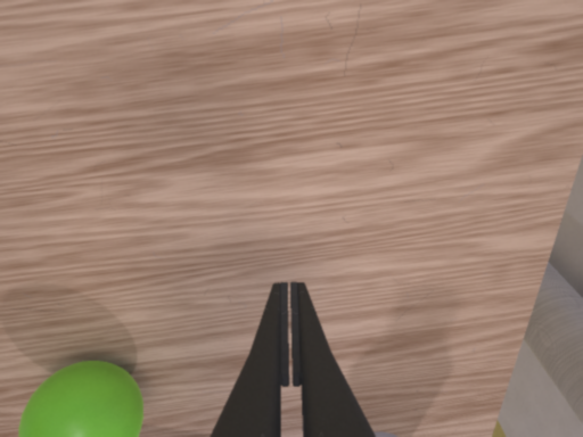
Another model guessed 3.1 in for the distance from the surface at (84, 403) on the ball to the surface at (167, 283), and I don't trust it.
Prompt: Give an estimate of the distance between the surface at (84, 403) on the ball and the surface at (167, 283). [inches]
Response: A string stretched from the surface at (84, 403) on the ball to the surface at (167, 283) would measure 3 in.

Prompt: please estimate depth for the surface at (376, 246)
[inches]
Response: The surface at (376, 246) has a depth from the camera of 9 in.

